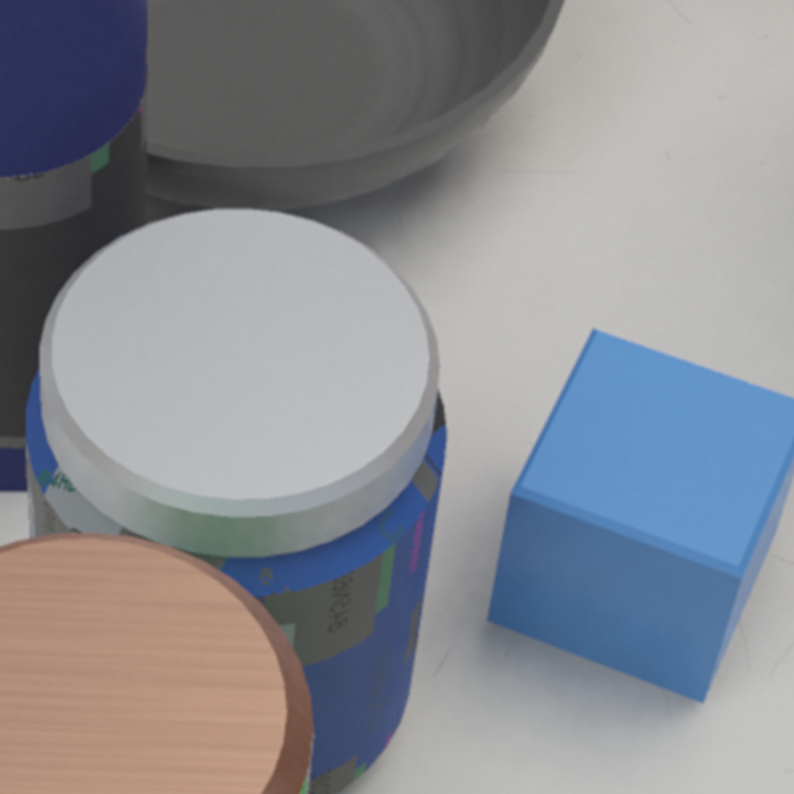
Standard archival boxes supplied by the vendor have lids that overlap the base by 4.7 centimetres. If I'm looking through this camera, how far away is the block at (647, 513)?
About 51.2 centimetres from the camera.

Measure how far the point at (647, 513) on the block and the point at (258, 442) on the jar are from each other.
Looks like 9.6 centimetres.

